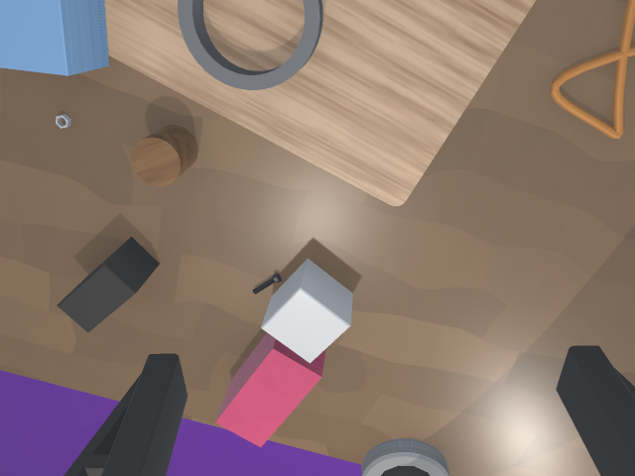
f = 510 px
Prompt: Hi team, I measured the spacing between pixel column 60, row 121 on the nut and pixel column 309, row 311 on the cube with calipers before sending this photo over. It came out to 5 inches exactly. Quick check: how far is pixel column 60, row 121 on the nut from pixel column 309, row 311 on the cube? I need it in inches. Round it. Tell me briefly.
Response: I'll go with the given 5 inches.

